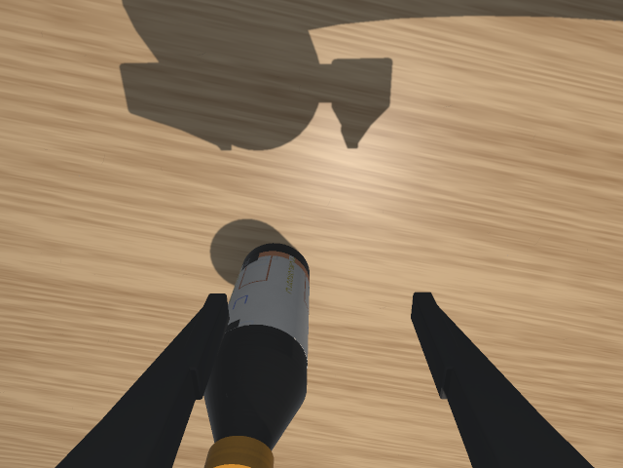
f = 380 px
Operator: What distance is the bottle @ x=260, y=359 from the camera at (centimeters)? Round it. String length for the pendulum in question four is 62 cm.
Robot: approximately 19 cm
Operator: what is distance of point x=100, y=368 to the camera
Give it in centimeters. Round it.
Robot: approximately 37 cm
